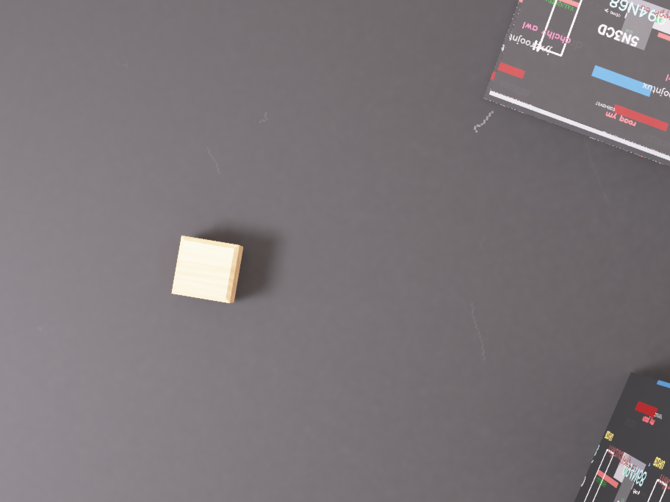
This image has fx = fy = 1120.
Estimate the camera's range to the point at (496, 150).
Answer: I'd say 15.9 in.
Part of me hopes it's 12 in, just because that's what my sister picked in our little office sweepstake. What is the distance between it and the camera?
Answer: I'd say 15.9 in.
